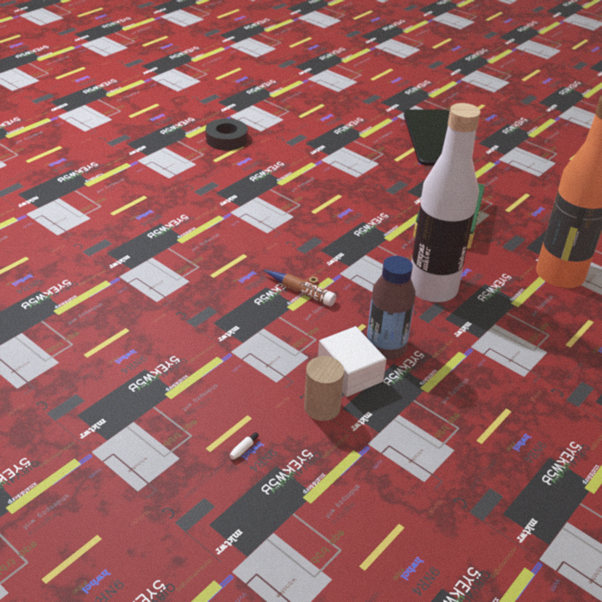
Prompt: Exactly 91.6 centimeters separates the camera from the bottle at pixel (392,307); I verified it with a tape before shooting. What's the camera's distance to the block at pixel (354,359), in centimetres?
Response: The block at pixel (354,359) sits 91.1 centimeters from the camera.

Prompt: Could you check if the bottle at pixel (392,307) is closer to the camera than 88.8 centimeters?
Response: No.

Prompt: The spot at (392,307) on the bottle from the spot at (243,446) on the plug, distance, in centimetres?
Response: Taking depth into account, the spot at (392,307) on the bottle and the spot at (243,446) on the plug are 22.5 centimeters apart.

